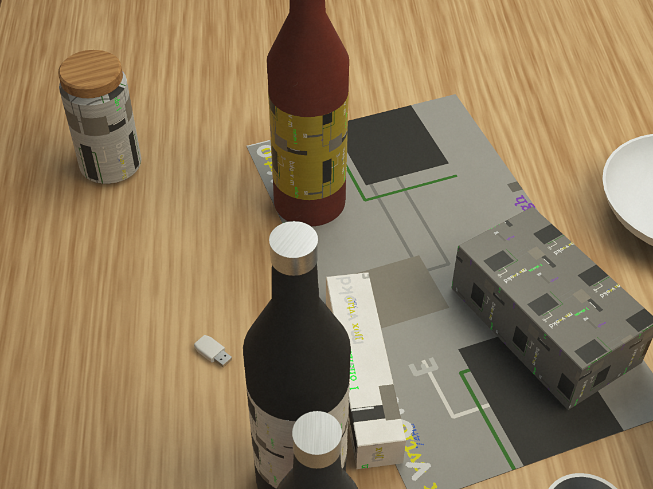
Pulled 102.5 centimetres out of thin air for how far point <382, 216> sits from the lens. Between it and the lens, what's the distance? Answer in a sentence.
The z-distance from the camera to point <382, 216> is 102.7 centimetres.
